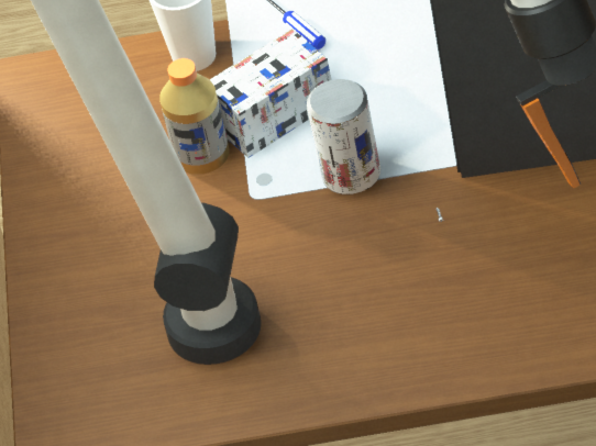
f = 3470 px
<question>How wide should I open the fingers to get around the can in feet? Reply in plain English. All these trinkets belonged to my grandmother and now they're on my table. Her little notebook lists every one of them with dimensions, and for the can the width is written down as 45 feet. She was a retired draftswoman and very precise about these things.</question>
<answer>It looks closer to 0.2 feet, so I'd double-check that 45 feet.</answer>
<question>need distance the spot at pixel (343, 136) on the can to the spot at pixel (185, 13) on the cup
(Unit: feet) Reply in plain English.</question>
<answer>0.9 feet</answer>
